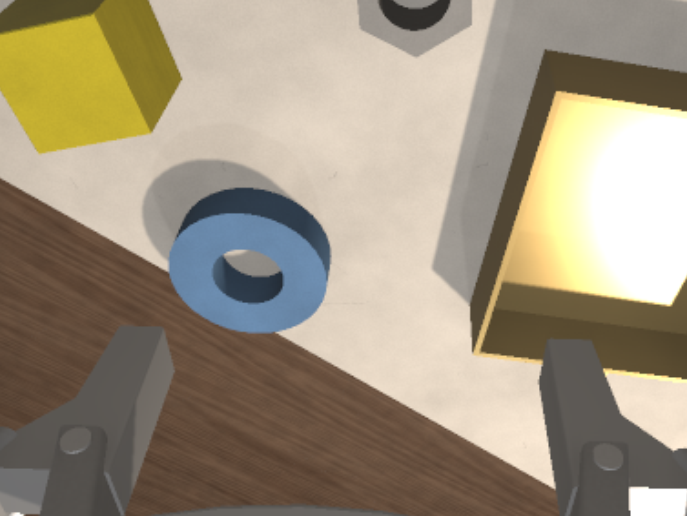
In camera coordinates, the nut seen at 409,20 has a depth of 263 mm.
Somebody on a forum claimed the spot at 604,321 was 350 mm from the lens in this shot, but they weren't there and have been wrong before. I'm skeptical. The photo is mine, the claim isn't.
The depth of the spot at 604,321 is 358 mm.
